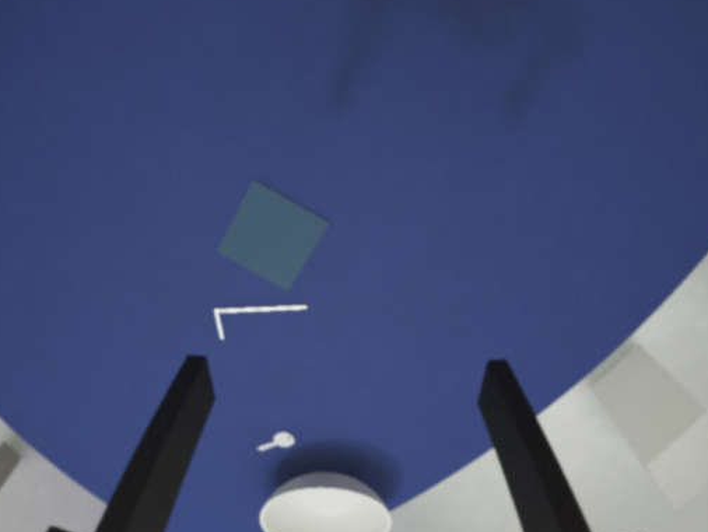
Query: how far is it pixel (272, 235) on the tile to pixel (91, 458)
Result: 41 cm.
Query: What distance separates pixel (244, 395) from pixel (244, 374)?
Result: 3 cm.
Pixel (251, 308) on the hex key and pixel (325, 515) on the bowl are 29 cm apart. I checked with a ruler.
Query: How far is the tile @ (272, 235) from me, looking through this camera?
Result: 31 cm.
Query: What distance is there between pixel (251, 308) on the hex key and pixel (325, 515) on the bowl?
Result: 29 cm.
